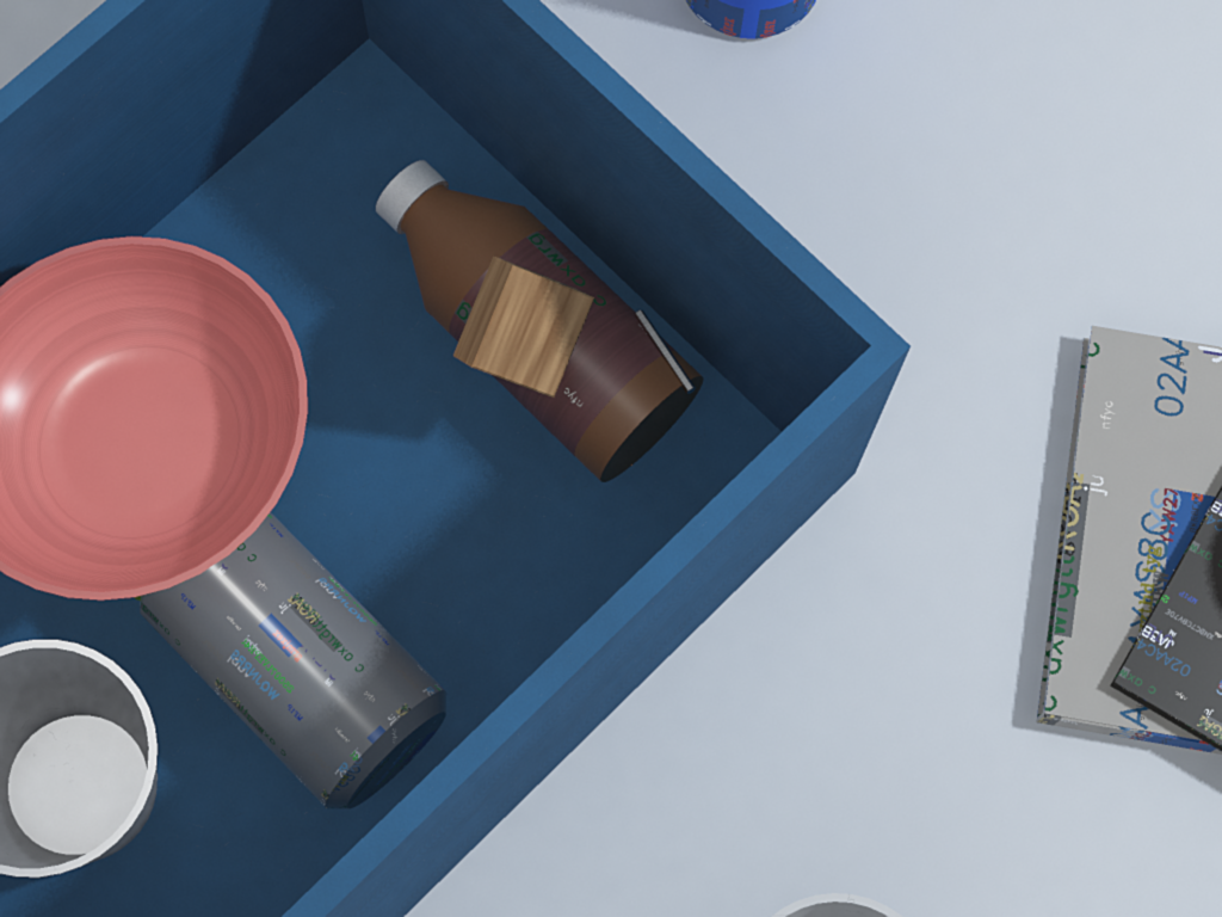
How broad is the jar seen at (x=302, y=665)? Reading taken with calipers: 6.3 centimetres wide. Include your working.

Real span ≈ 6.3 cm (your figure)
Answer: 6.3 cm
